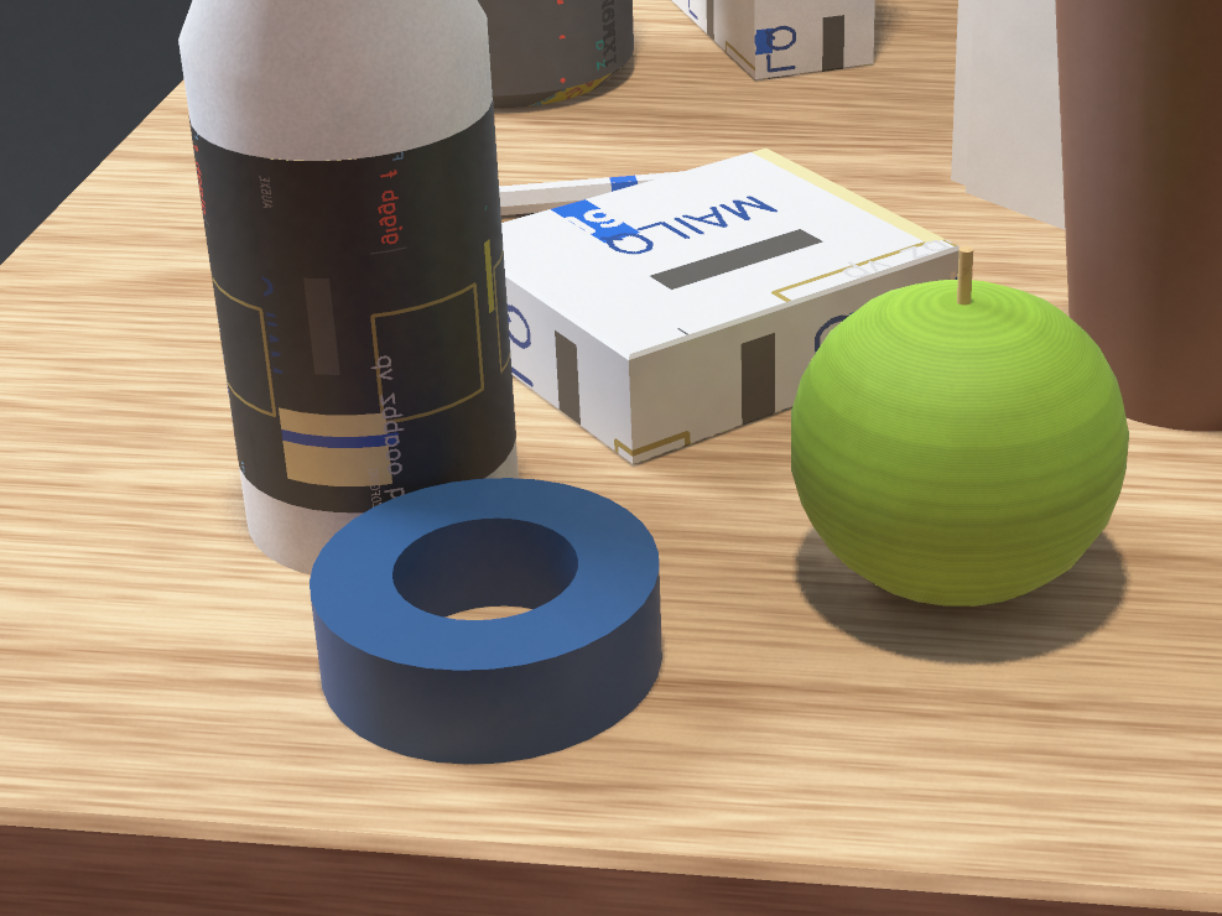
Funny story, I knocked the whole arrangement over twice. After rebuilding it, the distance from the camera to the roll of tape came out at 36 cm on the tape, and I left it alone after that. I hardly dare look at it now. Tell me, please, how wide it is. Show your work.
Depth: about 36.0 cm, as given
Opposite edges: (315, 632), (659, 609)
Span in the image = sqrt((659 - 315)^2 + (632 - 609)^2) = 345 px
Focal length: about 2140 px
Physical span = depth * span in the image / focal length = 36.0 * 345 / 2140 = 5.8 cm
